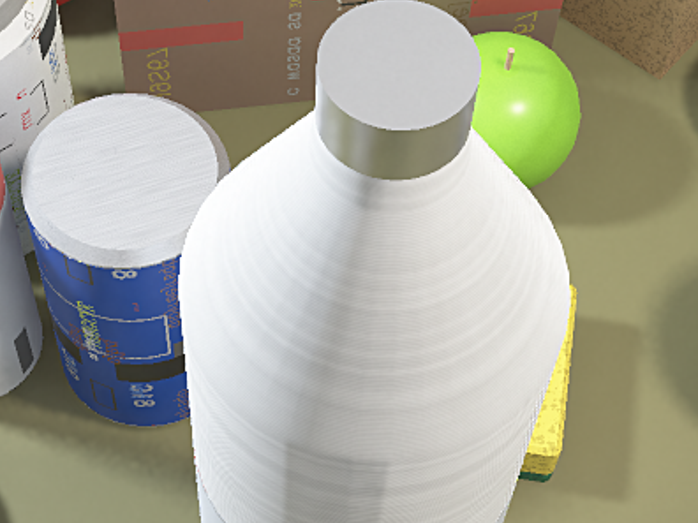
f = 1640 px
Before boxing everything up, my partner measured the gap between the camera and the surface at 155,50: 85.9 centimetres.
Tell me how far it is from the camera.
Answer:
85.9 centimetres
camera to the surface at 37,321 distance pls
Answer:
81 centimetres
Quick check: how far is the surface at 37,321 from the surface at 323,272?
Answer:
40.1 centimetres
